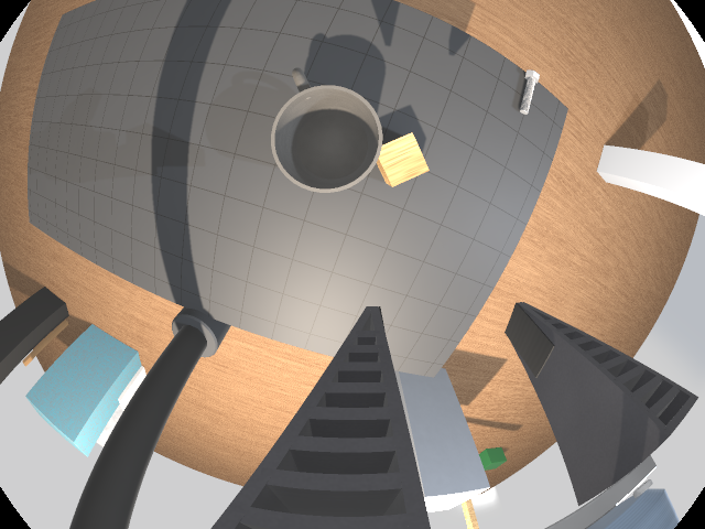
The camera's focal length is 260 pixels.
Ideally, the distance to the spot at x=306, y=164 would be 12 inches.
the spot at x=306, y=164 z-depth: 10.9 inches
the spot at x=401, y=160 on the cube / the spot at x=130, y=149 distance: 14.8 inches
